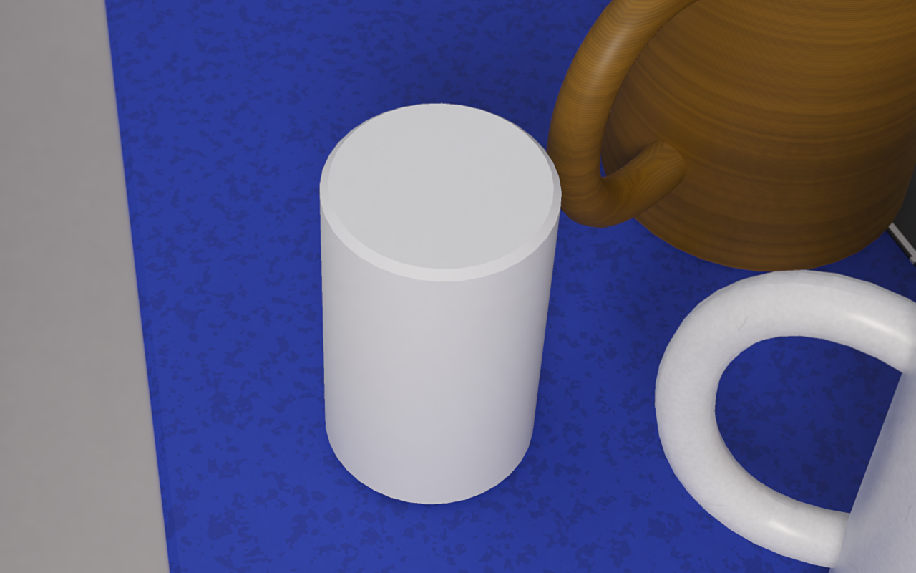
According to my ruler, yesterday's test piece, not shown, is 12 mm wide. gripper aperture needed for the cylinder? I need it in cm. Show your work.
Distance ~ 32.4 cm
Opposite edges: (323, 304), (548, 304)
Apparent size = 548 - 323 = 225 px
Focal length ~ 1860 px
Physical size = distance * apparent size / focal length = 32.4 * 225 / 1860 = 3.9 cm
